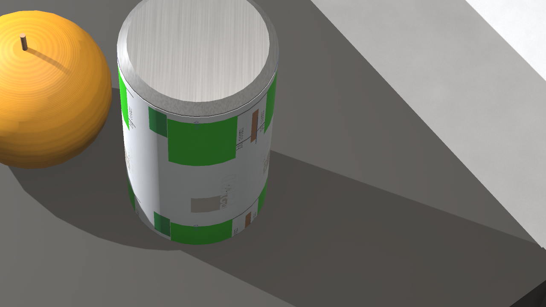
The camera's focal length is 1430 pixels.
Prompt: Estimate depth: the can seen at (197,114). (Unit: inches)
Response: ~22.3 inches

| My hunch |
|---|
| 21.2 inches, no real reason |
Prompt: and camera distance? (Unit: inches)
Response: ~22.3 inches

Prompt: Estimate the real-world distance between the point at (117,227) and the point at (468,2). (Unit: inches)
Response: ~18.1 inches

